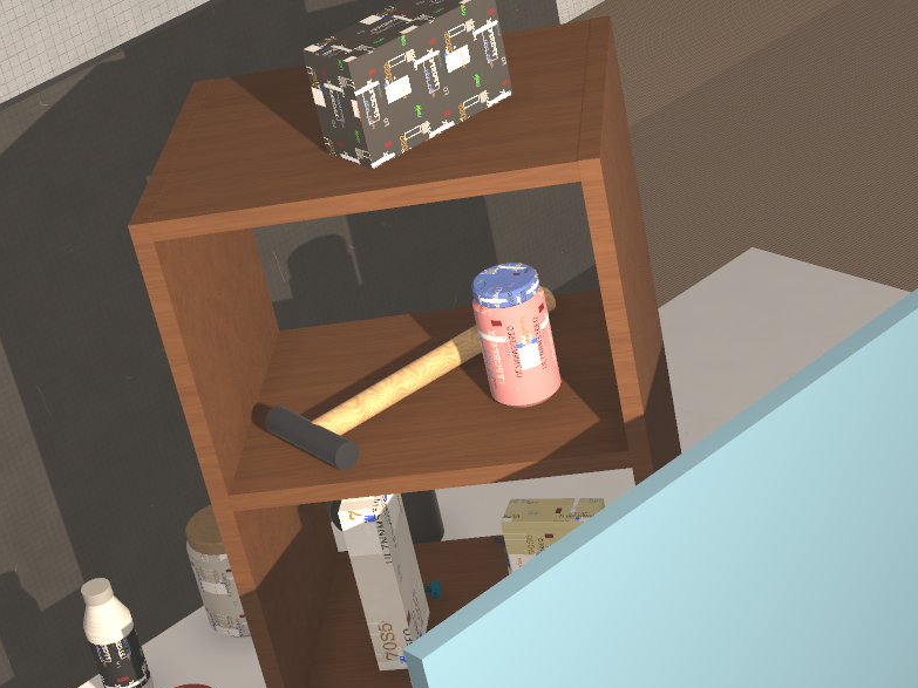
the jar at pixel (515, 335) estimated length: 0.13 m
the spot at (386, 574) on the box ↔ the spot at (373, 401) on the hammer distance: 0.18 m
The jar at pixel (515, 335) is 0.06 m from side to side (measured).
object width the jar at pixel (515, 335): 0.06 m
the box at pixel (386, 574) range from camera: 2 m
